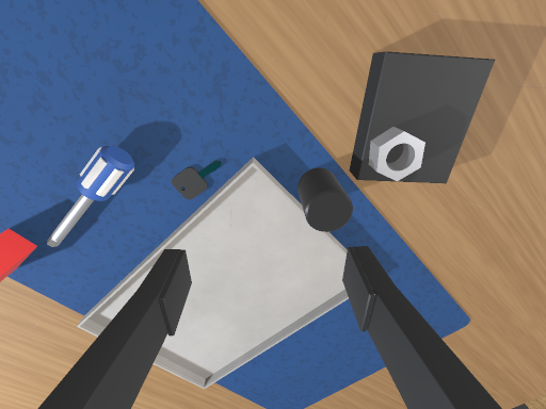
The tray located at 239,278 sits 28 centimetres from the camera.
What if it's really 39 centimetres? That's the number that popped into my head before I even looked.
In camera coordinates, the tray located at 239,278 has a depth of 28 centimetres.
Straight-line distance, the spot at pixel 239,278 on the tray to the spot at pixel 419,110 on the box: 22 centimetres.
